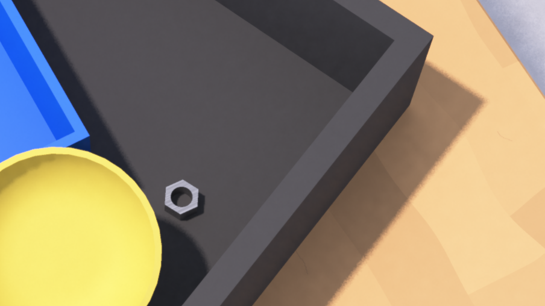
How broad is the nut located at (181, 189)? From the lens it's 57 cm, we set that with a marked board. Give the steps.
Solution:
Distance = 57.0 cm, as given
Endpoints: (165, 198), (197, 201)
Apparent size = √((197 - 165)² + (201 - 198)²) = 32 px
Focal length ≈ 1630 px
Actual size = distance × apparent size / focal length = 57.0 × 32 / 1630 = 1.1 cm
